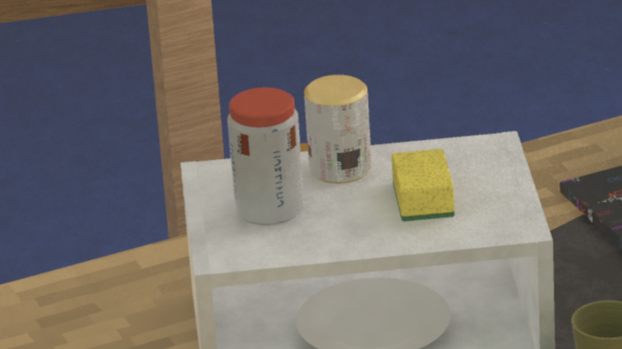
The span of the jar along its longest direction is 0.16 m.
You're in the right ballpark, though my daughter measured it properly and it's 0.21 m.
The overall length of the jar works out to 0.21 m.
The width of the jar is 0.1 m.
